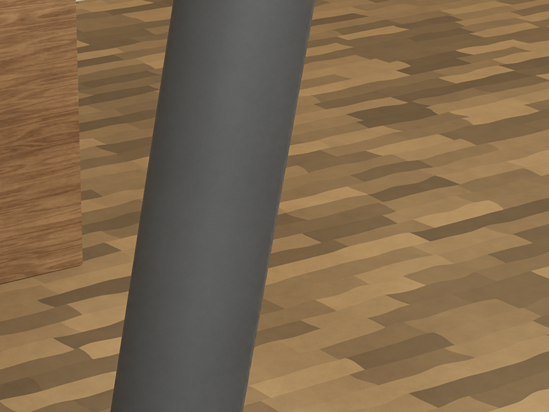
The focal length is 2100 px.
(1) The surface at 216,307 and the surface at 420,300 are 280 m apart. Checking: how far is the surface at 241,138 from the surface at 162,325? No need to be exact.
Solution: 11 cm
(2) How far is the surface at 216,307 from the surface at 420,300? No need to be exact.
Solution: That 280 m doesn't fit this picture. I'd estimate 275 cm.
